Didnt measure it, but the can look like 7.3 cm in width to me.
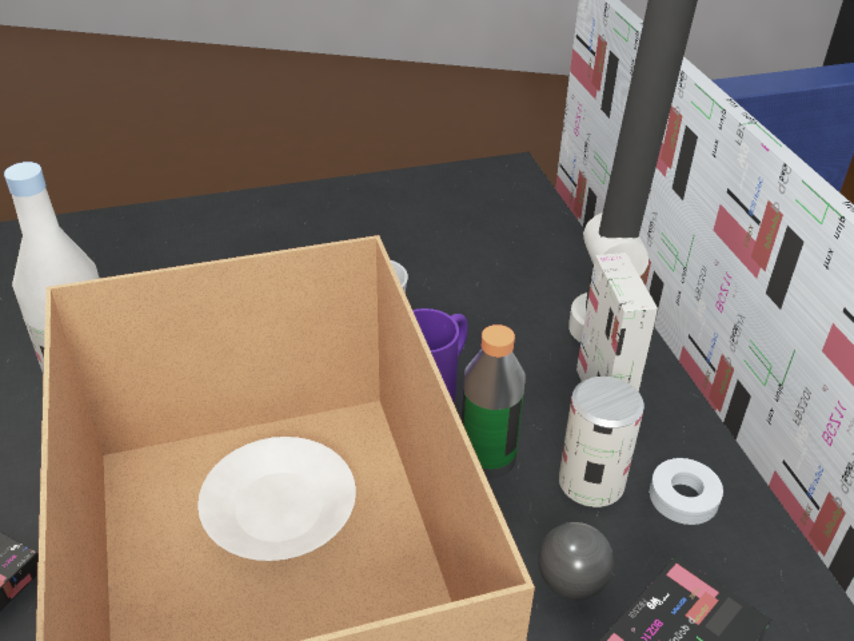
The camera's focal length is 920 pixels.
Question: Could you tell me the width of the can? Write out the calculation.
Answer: Depth ~ 86.3 cm
Opposite edges: (565, 434), (632, 448)
Span in the image = sqrt((632 - 565)**2 + (448 - 434)**2) = 68 px
Actual span = depth * span in the image / focal length = 86.3 * 68 / 920 = 6.4 cm
